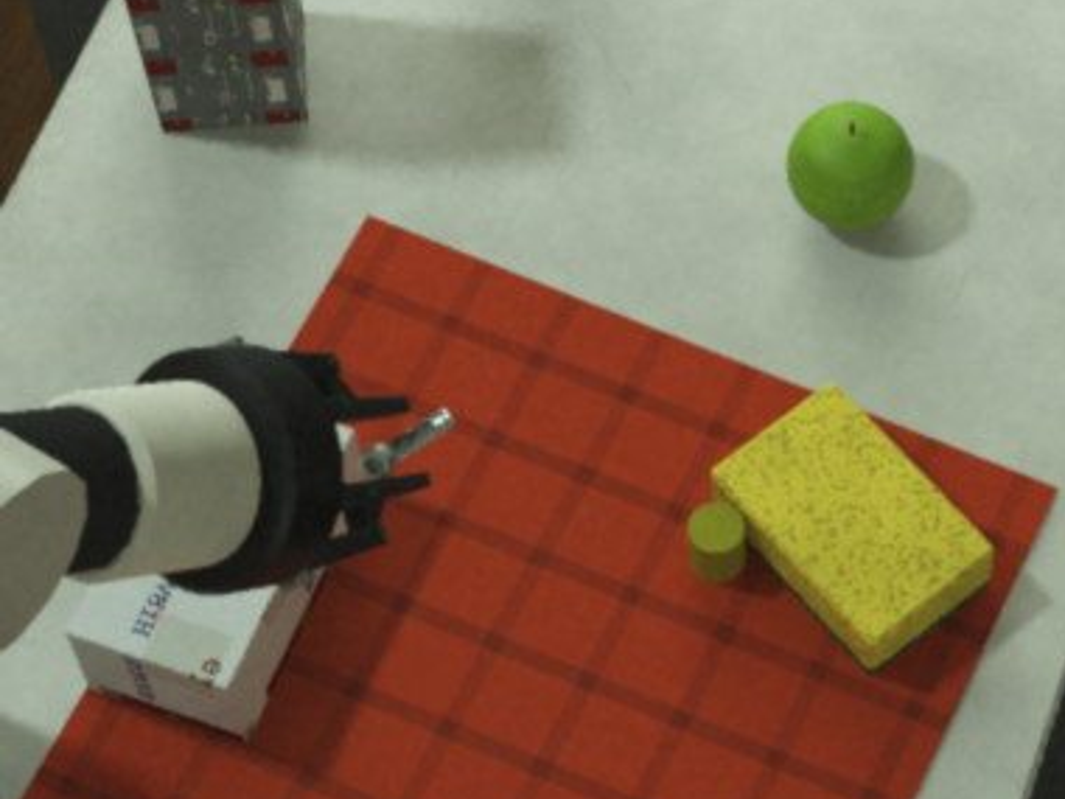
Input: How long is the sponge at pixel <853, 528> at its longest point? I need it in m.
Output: 0.11
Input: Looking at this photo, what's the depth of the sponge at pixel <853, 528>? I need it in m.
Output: 1.53
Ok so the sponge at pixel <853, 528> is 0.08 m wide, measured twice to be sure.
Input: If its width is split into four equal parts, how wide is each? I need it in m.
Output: 0.02
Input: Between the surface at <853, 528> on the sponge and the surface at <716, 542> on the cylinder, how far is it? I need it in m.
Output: 0.06
